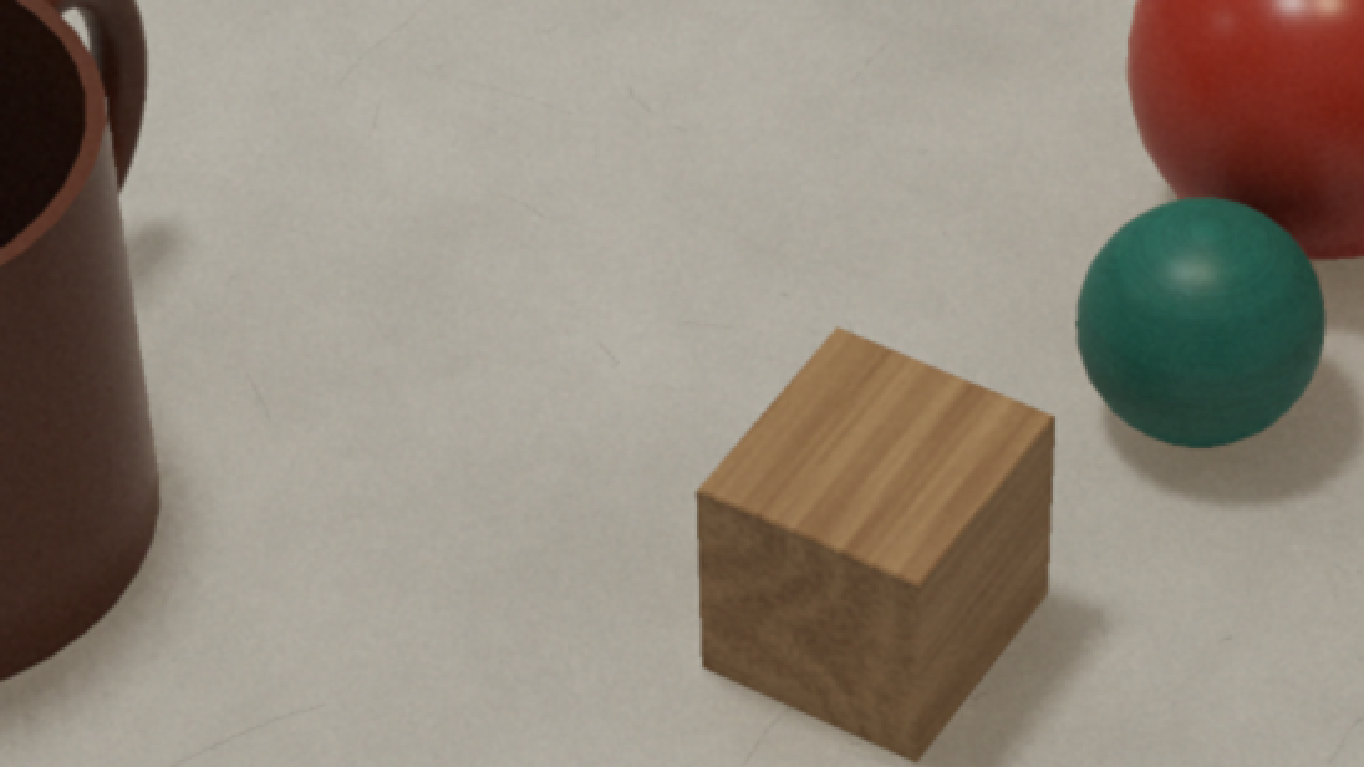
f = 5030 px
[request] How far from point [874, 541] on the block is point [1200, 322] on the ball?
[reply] 3.1 in
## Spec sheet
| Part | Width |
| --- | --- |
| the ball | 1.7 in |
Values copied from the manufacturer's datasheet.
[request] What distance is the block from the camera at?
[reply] 32.2 in
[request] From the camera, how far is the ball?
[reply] 34 in
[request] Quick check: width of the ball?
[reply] 1.7 in
